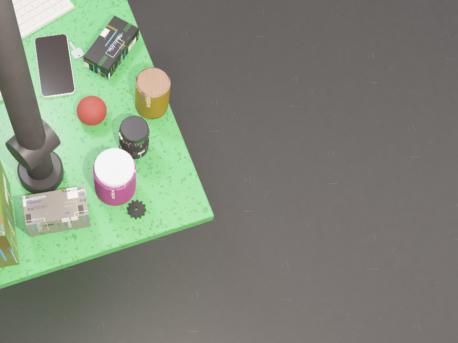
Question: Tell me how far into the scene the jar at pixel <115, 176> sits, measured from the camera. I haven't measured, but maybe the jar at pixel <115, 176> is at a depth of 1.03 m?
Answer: around 1.44 m

